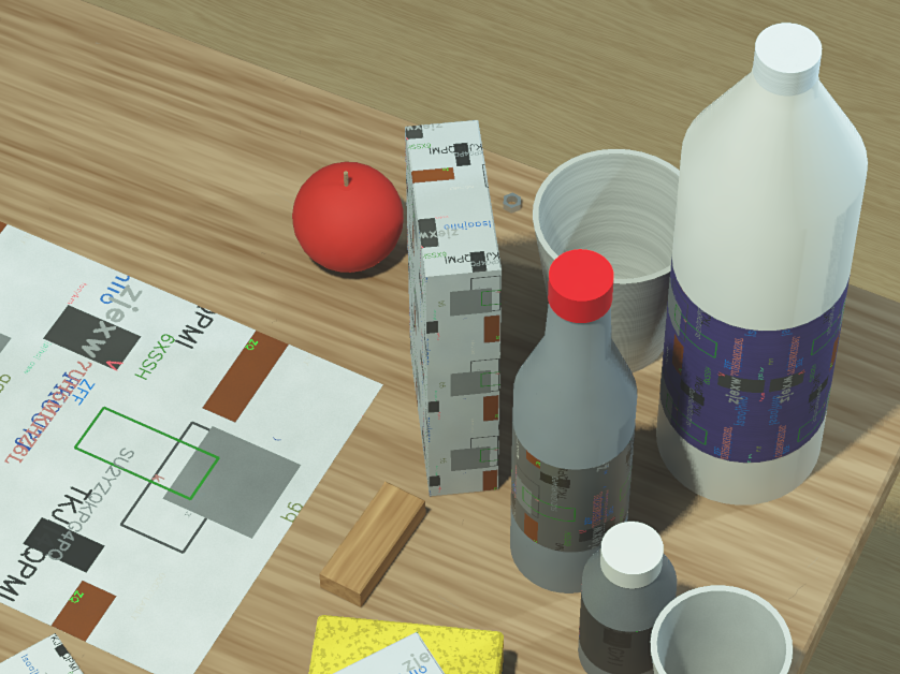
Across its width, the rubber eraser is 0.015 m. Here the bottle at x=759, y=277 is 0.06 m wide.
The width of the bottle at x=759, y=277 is 0.06 m.
